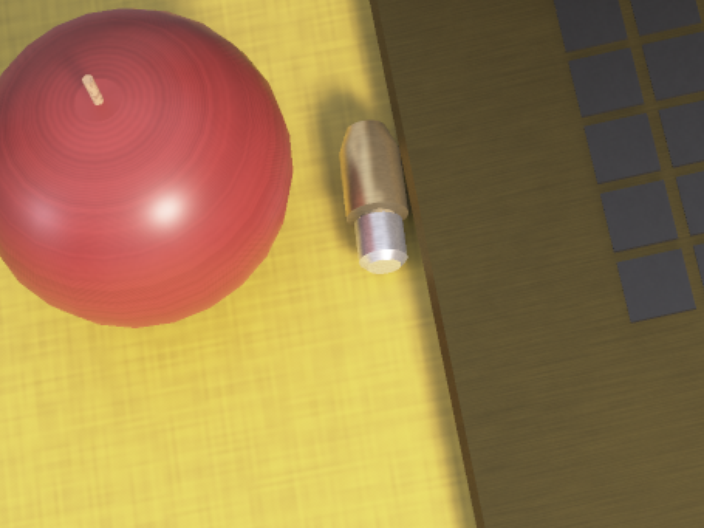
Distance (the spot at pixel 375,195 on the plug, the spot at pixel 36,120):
0.09 metres
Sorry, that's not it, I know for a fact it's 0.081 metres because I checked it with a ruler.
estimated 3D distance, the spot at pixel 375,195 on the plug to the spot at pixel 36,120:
0.081 metres
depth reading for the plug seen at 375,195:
0.55 metres
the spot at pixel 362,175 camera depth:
0.552 metres
